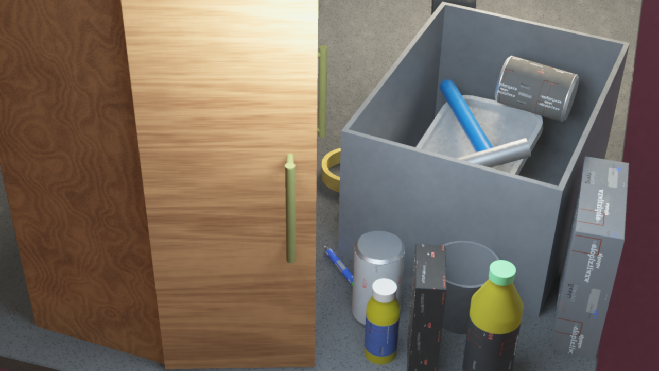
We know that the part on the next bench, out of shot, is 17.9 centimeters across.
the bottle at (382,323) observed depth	132.1 centimeters
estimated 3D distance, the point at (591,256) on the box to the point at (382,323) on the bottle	26.9 centimeters
